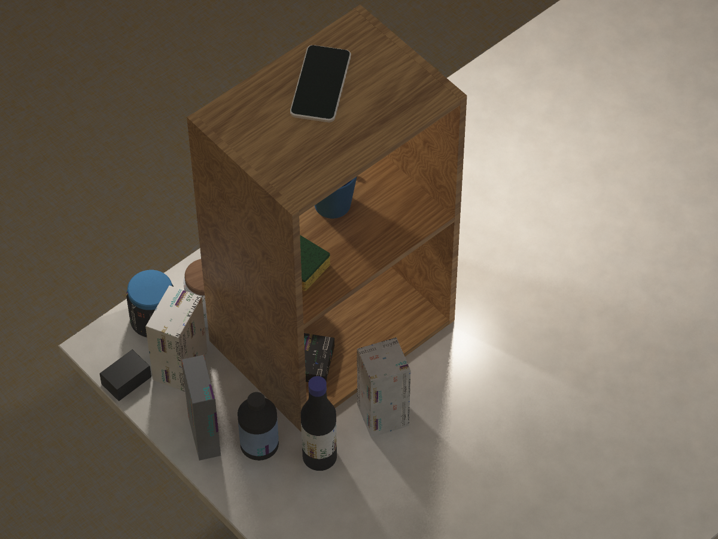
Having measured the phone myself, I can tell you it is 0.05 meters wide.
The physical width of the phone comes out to 0.05 meters.
